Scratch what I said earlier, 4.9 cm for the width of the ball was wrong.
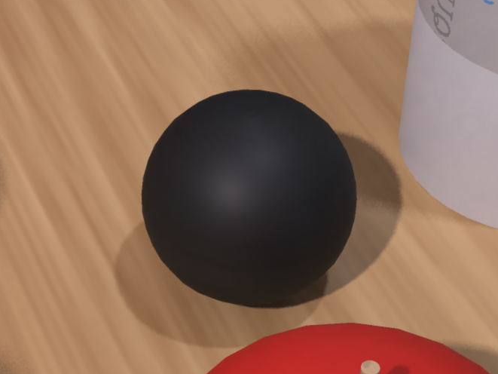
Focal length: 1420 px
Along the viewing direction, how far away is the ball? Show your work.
Real span ≈ 4.2 cm
Opposite edges: (142, 197), (356, 197)
Apparent span = 356 - 142 = 214 px
Distance from the camera = focal length * real span / apparent span = 1420 * 4.2 / 214 = 27.9 cm
